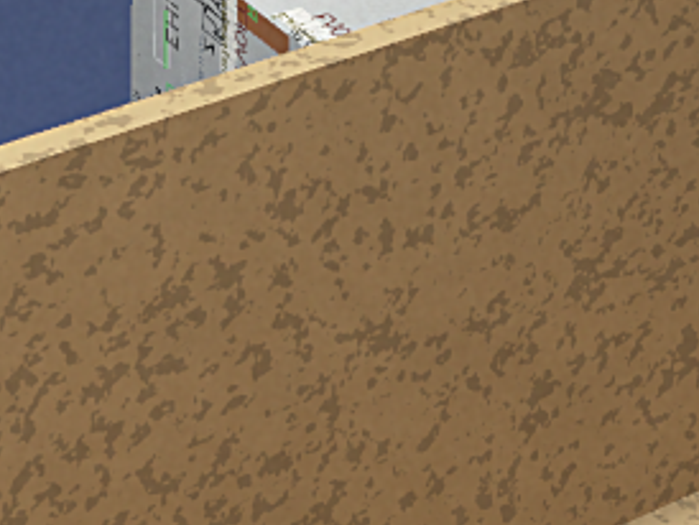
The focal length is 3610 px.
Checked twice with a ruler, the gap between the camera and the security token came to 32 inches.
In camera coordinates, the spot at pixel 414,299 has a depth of 23.7 inches.
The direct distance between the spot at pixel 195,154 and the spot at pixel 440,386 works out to 3.2 inches.
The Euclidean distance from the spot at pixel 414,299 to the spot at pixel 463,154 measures 1 inch.
